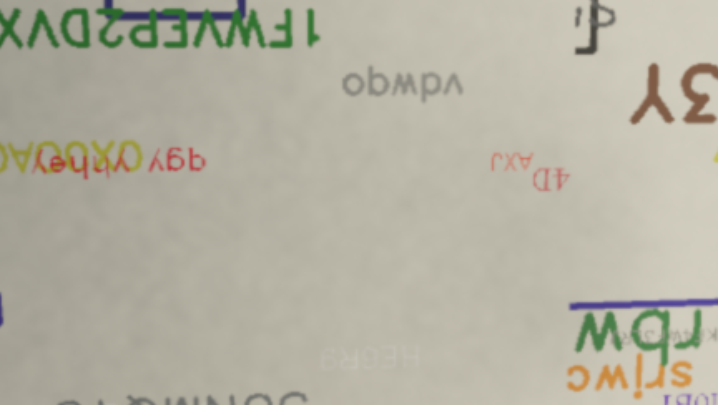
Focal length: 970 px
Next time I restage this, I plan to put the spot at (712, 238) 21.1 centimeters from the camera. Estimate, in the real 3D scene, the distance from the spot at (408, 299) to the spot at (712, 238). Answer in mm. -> It's about 51 mm.
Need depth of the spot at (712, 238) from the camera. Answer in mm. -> About 156 mm.
